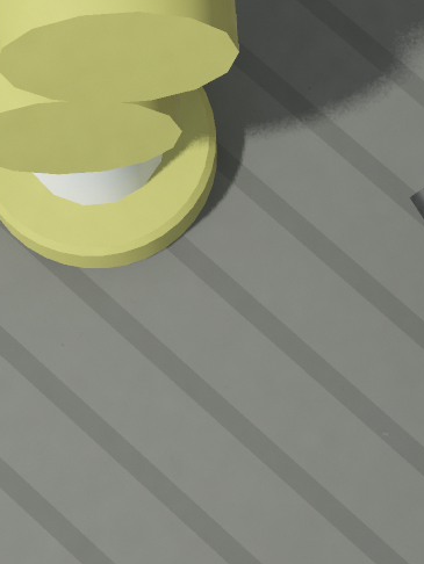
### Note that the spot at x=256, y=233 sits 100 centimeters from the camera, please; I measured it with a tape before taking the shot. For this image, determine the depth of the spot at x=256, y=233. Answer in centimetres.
100 centimeters.

